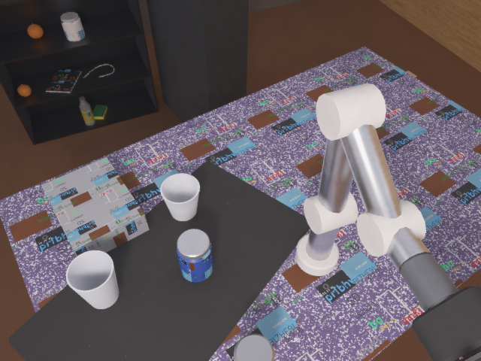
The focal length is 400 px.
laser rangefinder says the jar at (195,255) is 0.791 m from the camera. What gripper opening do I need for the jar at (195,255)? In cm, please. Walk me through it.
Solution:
Distance = 79.1 cm, as given
Opposite edges: (178, 256), (211, 254)
Apparent size = sqrt((211 - 178)^2 + (256 - 254)^2) = 33 px
Actual size = distance * apparent size / focal length = 79.1 * 33 / 400 = 6.5 cm
